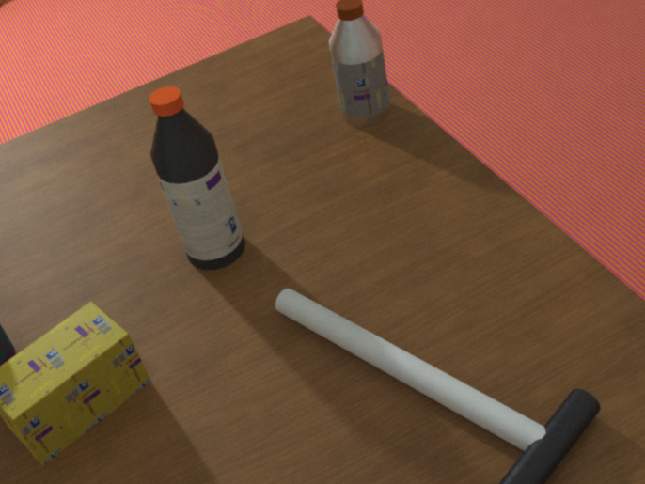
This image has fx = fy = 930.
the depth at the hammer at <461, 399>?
0.778 m
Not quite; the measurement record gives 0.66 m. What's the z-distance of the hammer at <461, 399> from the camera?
0.66 m
